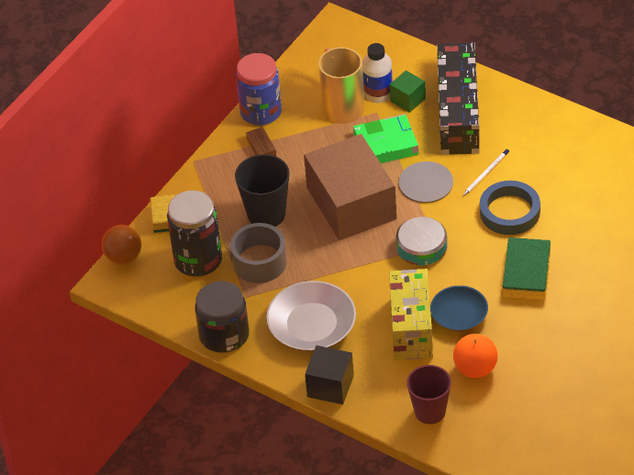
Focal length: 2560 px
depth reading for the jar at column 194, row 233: 4.18 meters
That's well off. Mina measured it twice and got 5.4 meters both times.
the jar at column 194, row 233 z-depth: 5.4 meters
